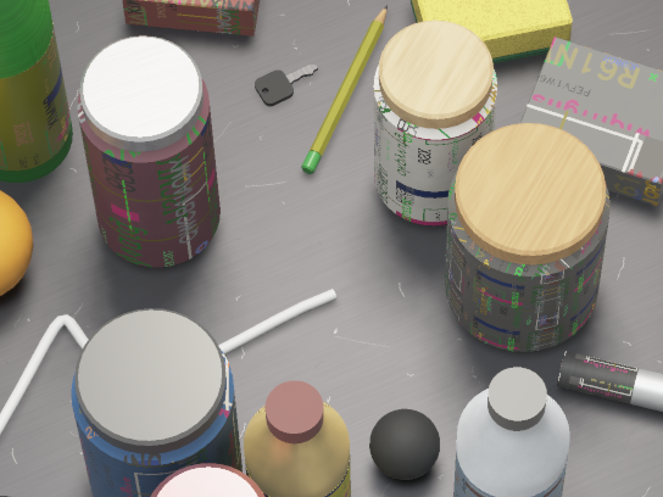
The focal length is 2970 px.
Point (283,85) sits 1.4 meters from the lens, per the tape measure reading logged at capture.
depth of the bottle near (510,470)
About 1.2 meters
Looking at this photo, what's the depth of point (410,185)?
About 1.33 meters
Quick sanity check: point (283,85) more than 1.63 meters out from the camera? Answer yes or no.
No
